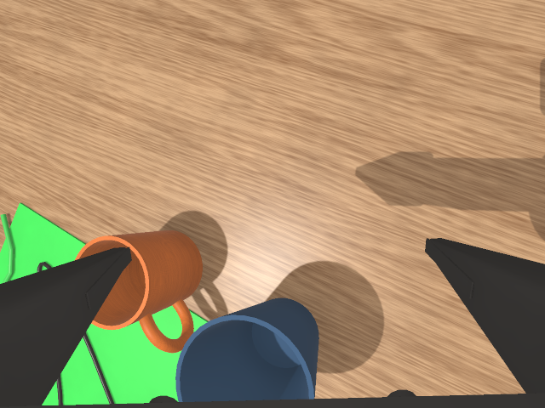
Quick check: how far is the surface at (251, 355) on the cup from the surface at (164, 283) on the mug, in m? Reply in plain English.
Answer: Straight-line distance, the surface at (251, 355) on the cup to the surface at (164, 283) on the mug: 0.098 meters.
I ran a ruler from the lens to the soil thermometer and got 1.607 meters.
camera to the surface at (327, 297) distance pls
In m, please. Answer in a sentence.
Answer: Relative to the camera, the surface at (327, 297) sits at a depth of 0.31 meters.
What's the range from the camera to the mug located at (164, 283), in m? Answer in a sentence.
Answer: The camera sees the mug located at (164, 283) at a depth of 0.279 meters.
